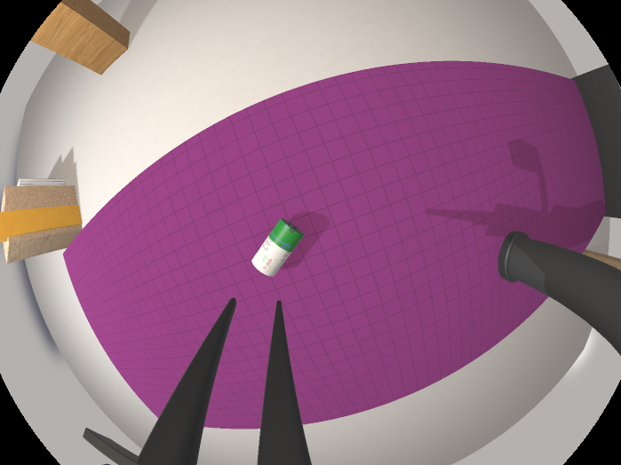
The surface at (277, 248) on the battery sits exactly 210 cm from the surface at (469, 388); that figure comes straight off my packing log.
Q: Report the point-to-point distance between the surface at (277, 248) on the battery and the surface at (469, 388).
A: 210 cm
